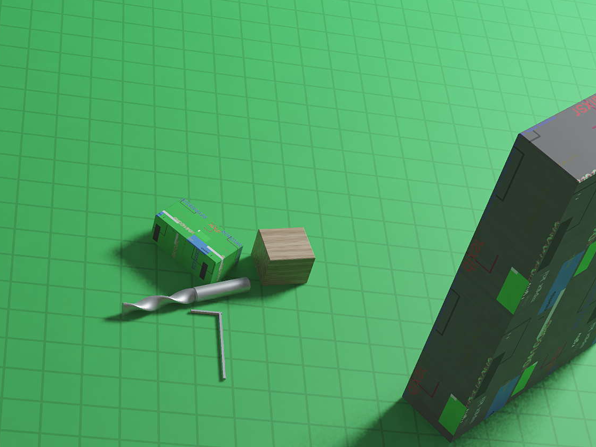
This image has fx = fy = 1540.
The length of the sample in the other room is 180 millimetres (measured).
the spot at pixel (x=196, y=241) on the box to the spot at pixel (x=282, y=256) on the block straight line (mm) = 71
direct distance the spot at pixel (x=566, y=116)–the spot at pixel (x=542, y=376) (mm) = 288
